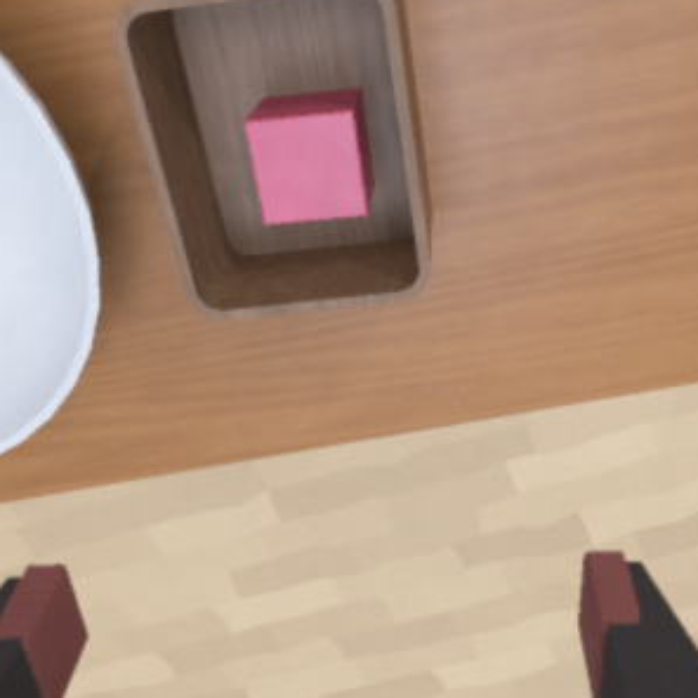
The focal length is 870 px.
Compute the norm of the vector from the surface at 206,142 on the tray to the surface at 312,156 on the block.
About 0.05 m
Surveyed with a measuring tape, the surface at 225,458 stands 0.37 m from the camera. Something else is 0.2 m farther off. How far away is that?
0.57 m
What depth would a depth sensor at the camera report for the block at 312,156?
About 0.27 m
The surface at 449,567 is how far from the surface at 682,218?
About 0.19 m
